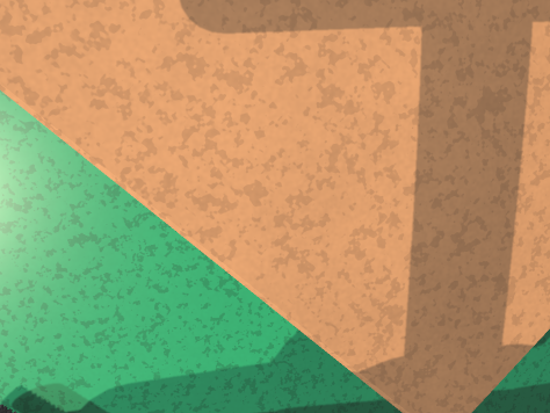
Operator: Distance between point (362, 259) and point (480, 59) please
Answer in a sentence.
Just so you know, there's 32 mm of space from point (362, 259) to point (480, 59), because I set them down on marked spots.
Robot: The stated value is 32 mm.
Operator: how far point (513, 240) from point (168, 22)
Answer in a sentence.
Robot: I get 58 mm.
